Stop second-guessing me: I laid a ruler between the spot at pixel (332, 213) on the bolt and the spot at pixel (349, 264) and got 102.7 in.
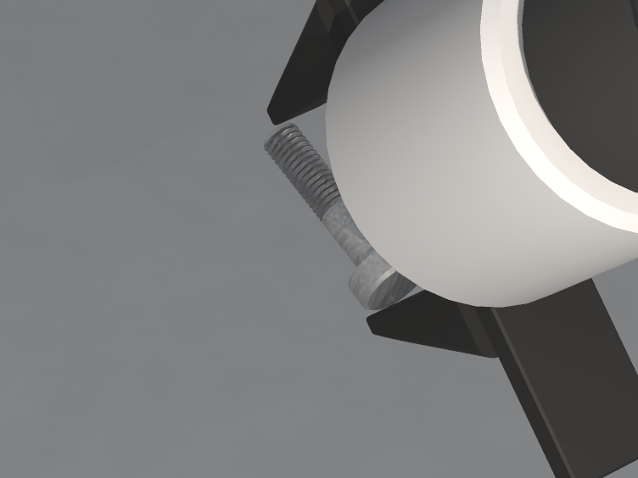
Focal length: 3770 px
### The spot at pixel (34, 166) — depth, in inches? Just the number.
140.9

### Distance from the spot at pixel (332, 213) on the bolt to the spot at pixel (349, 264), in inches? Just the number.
102.7

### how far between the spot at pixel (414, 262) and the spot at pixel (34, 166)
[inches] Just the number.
111.1

